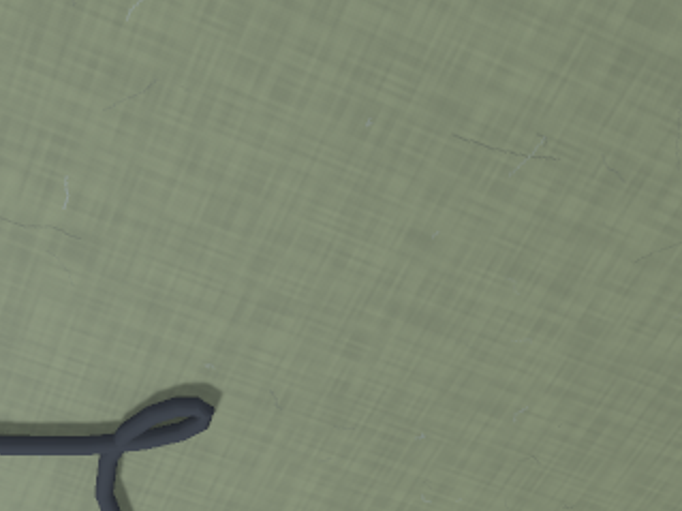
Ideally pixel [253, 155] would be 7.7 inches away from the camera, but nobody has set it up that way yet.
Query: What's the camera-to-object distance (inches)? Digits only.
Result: 8.6
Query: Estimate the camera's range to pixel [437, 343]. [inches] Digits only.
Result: 9.7
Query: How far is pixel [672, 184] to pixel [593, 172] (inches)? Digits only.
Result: 0.8
